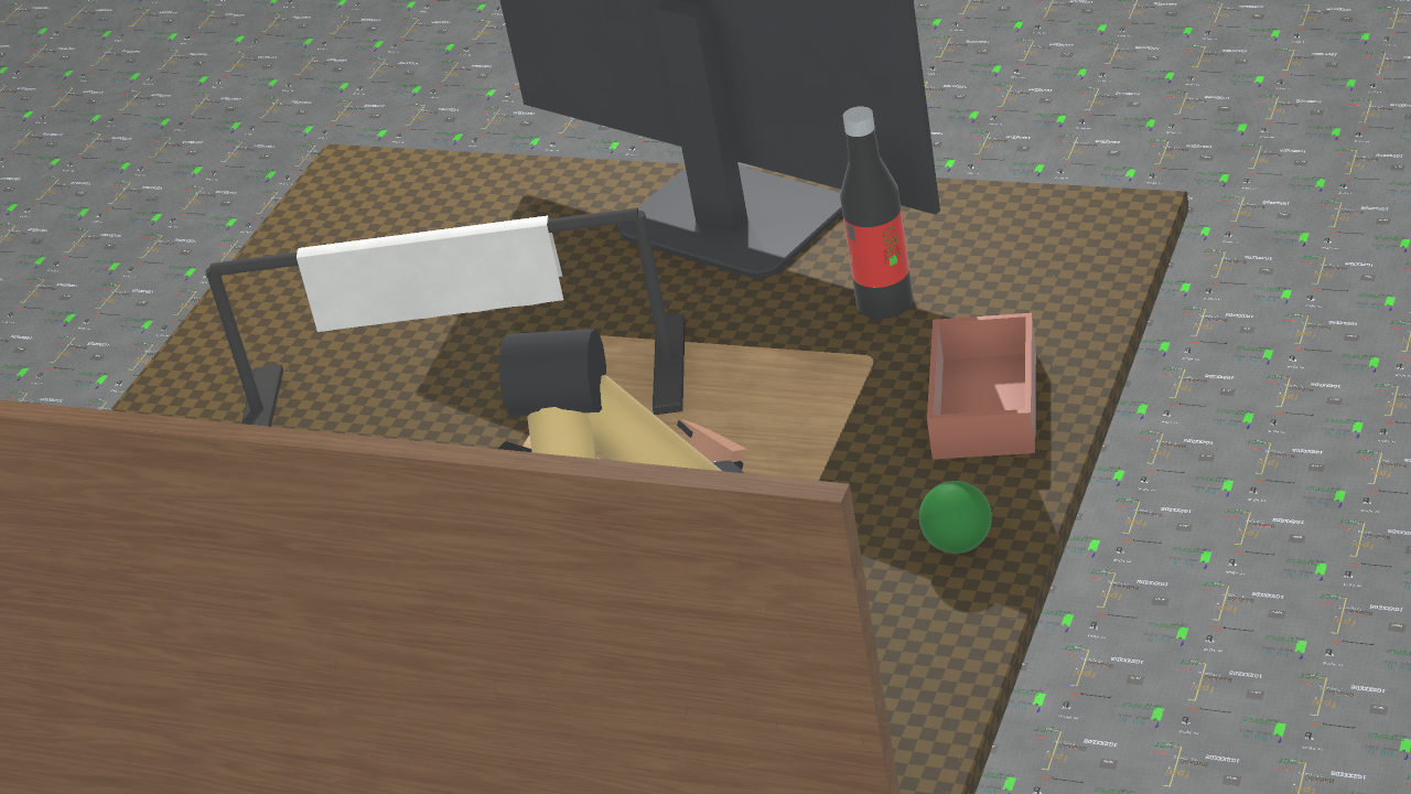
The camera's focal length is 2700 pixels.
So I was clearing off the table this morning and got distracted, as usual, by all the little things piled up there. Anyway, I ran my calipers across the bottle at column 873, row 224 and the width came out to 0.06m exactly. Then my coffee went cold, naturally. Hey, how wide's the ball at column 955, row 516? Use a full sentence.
The physical width of the ball at column 955, row 516 comes out to 0.07m.
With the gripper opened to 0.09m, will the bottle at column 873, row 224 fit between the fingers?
yep
